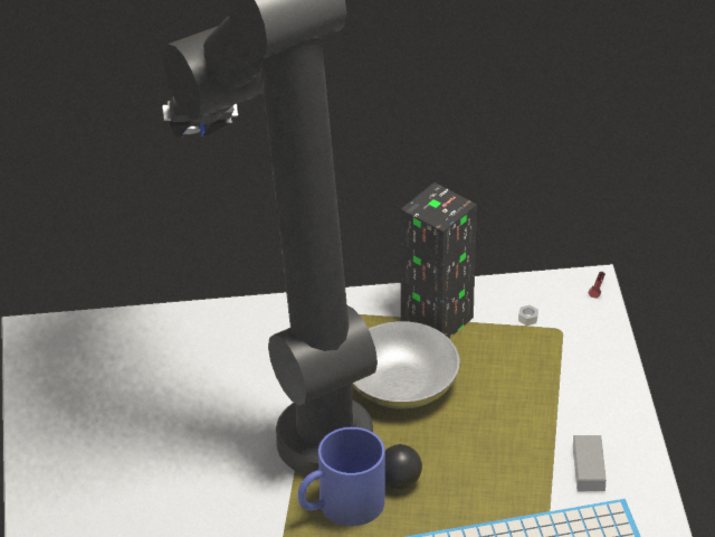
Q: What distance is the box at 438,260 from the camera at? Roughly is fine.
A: 3.3 metres.
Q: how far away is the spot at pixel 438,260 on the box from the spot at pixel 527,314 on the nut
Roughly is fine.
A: 0.2 metres.
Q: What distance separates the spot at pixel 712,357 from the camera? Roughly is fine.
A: 4.4 metres.
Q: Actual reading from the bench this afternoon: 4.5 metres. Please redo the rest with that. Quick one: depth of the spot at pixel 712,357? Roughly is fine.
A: 4.5 metres.
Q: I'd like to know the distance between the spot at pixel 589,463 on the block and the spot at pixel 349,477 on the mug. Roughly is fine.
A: 0.3 metres.
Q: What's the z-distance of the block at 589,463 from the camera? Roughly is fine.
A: 3.3 metres.
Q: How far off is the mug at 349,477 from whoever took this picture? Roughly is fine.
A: 3.2 metres.
